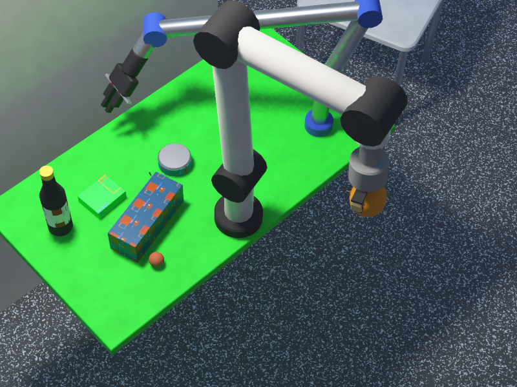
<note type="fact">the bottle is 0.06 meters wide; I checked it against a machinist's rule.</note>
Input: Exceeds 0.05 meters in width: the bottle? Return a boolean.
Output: True
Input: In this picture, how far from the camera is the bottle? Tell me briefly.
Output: Depth: 2.37 meters.
